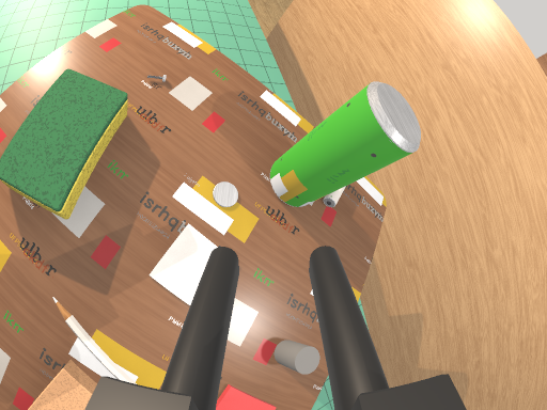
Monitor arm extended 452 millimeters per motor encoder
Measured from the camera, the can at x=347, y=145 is 157 millimeters away.
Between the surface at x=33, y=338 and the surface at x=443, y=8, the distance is 767 millimeters.
